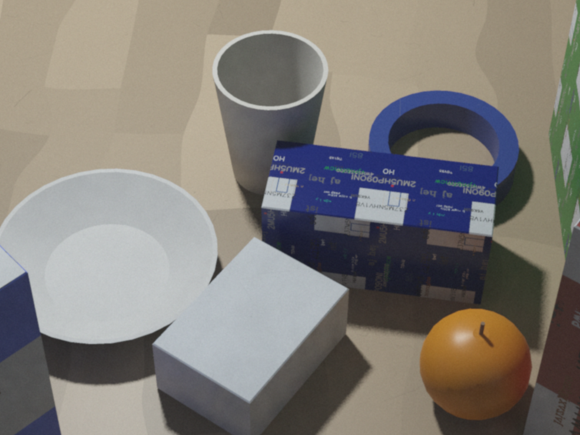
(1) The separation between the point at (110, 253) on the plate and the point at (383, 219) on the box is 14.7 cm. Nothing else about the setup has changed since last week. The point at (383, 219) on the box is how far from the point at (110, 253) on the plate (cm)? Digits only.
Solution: 14.7
